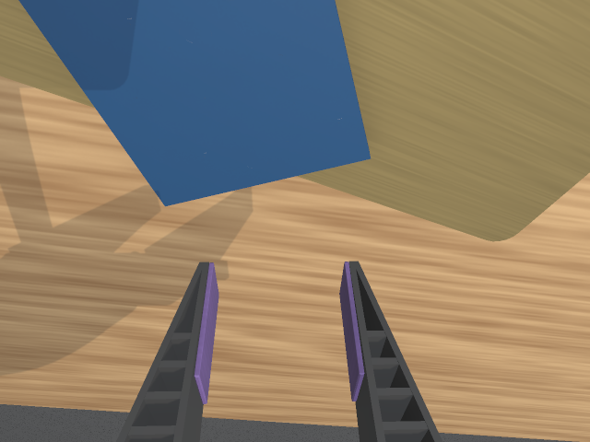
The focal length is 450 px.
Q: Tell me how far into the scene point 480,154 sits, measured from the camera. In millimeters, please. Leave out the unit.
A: 183
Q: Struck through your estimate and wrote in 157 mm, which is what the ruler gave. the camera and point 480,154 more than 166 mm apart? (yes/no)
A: No
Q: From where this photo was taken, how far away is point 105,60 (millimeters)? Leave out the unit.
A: 126
